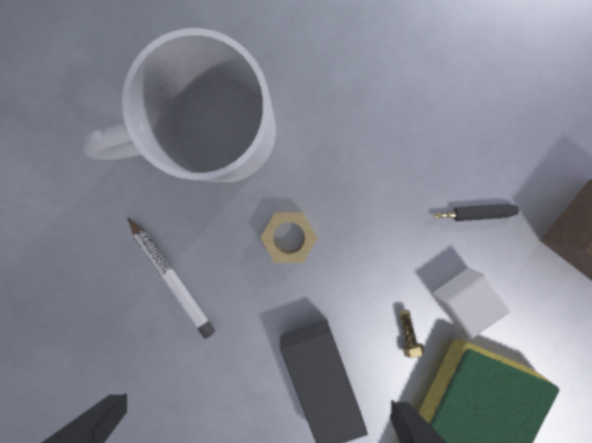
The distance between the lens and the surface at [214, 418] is 339 mm.
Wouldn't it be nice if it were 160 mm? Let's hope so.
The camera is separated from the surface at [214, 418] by 339 mm.
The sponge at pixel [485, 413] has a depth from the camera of 311 mm.
